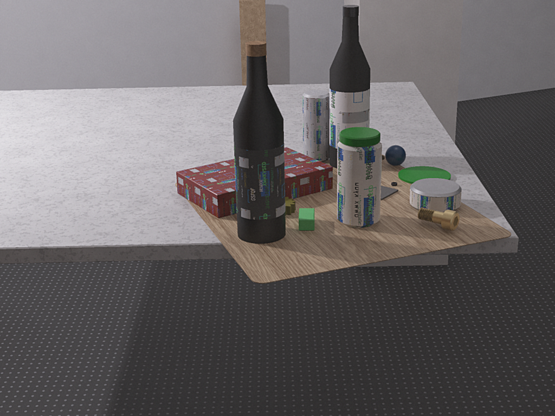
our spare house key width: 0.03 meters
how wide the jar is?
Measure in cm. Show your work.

Depth ≈ 133.1 cm
Endpoints: (337, 176), (380, 177)
Size in the image = √((380 − 337)² + (177 − 176)²) = 43 px
Focal length ≈ 850 px
Actual size = depth × size in the image ÷ focal length = 133.1 × 43 ÷ 850 = 6.7 cm
